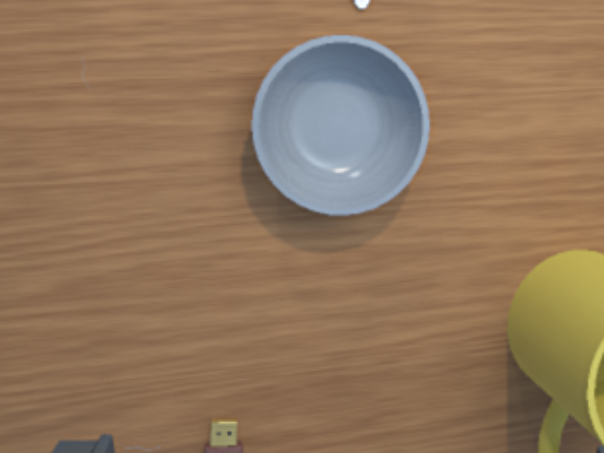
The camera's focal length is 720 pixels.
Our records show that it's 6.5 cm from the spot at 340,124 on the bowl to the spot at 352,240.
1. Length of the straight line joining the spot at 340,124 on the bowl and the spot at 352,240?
Straight line: 6.5 cm.
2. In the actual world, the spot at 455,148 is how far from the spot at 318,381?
It comes to 15.3 cm.
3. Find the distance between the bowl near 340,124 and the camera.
That's 38.3 cm.
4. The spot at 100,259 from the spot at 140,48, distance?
I get 11.2 cm.
